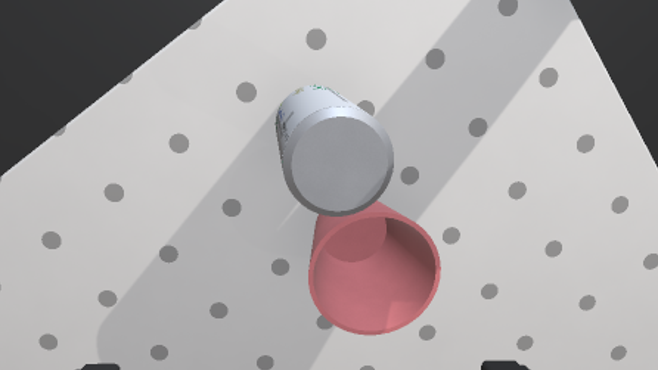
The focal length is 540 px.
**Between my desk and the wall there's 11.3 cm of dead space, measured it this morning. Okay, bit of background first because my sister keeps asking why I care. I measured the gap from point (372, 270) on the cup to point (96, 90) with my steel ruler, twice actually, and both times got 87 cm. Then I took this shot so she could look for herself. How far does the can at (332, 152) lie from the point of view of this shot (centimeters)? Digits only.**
20.8

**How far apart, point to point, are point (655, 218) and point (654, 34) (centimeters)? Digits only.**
93.8

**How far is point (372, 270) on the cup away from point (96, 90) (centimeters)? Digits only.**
87

